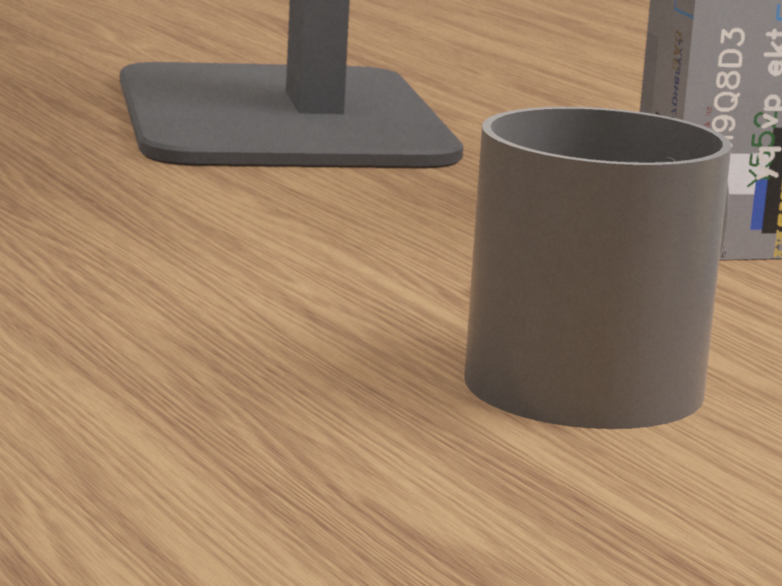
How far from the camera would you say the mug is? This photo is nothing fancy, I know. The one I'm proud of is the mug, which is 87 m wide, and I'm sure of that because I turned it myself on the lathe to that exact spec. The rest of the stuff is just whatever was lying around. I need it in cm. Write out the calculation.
87 m can't be right, so I'll go by the picture.
Physical span ≈ 8.7 cm
Edges: (473, 259), (717, 276)
Span in the image = √((717 - 473)² + (276 - 259)²) = 245 px
Focal length ≈ 2070 px
Depth = focal length · physical span / span in the image = 2070 · 8.7 / 245 = 73.5 cm
